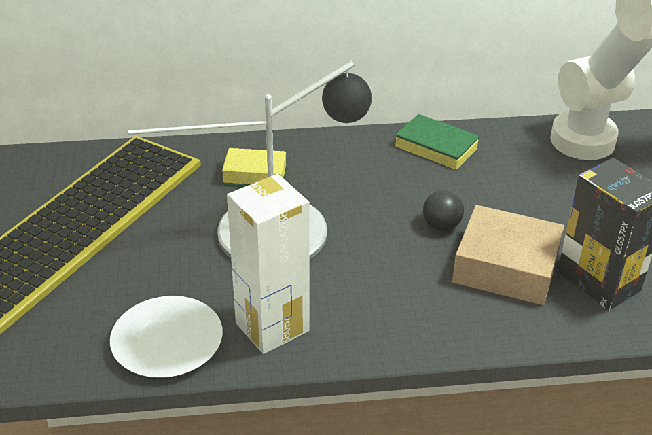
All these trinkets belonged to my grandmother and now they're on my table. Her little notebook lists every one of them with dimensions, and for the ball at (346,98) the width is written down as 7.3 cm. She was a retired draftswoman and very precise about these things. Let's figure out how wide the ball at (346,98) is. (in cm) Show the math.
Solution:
Actual size ≈ 7.3 cm (given)
No estimate is needed, so the answer is 7.3 cm.
